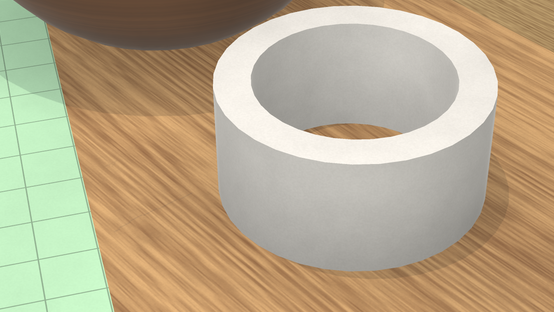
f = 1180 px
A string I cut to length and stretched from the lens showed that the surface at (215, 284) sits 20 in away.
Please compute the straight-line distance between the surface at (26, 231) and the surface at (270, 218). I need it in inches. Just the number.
4.5
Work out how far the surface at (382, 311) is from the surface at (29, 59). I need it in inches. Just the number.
10.5
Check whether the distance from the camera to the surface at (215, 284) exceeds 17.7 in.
yes
